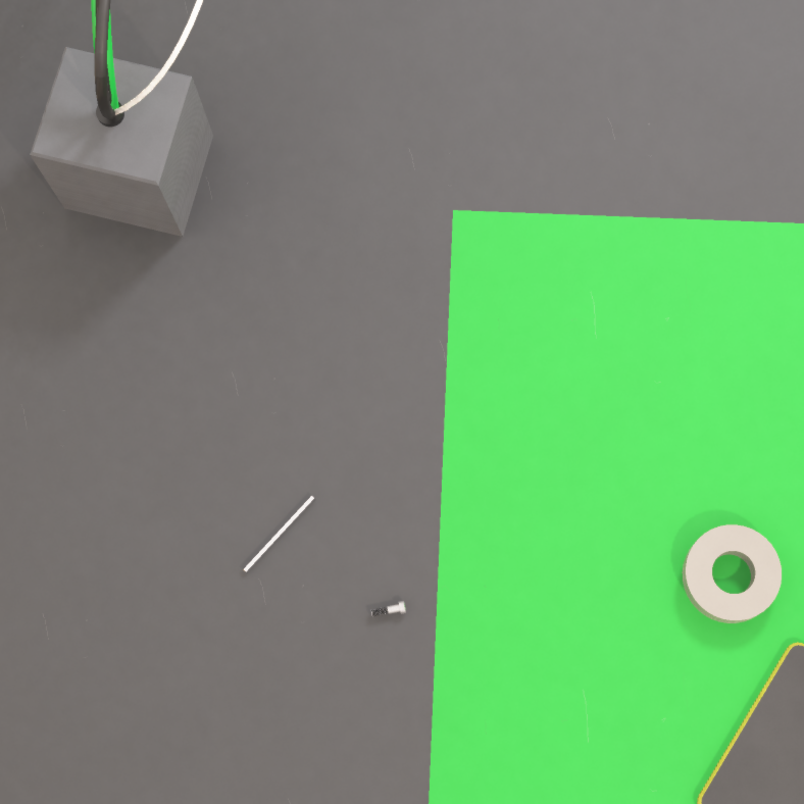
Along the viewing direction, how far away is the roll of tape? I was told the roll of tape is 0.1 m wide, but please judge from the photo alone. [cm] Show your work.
Actual size ≈ 7.3 cm
Endpoints: (697, 608), (766, 539)
Size in pixels = √((766 - 697)² + (608 - 539)²) = 98 px
Focal length ≈ 1690 px
Depth = focal length · actual size / size in pixels = 1690 · 7.3 / 98 = 125.9 cm
